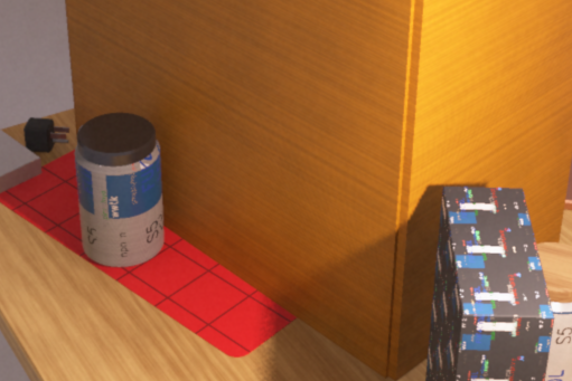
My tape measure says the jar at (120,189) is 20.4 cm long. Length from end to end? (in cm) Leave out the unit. 20.4
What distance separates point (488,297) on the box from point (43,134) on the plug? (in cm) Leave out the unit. 89.5
